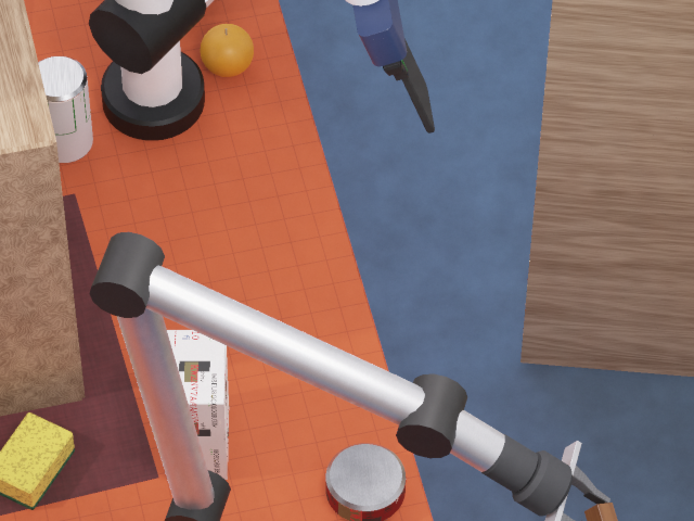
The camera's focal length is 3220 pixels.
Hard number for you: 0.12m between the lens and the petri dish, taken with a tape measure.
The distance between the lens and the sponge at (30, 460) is 3.42m.
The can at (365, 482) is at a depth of 3.41m.
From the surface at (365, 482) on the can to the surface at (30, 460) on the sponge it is 0.36m.
